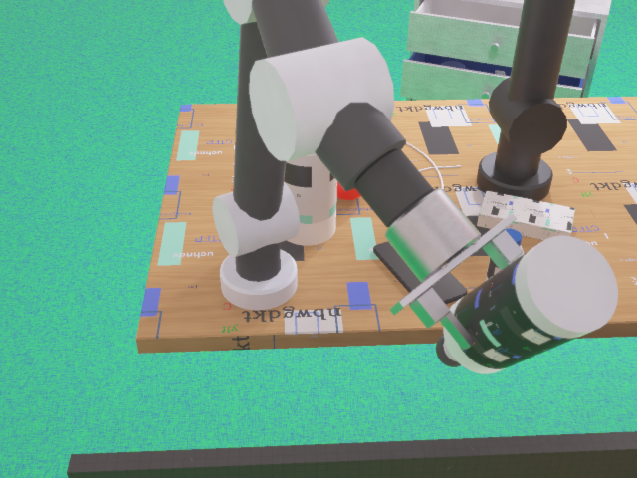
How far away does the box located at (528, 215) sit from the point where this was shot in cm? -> 114.5 centimetres
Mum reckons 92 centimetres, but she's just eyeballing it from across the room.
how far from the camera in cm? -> 114.5 centimetres
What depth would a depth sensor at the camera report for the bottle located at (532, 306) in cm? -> 46.5 centimetres
